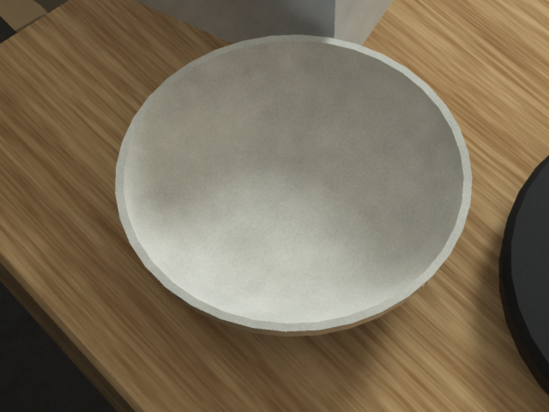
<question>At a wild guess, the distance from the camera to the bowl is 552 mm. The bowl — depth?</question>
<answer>About 498 mm</answer>
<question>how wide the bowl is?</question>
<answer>About 126 mm</answer>
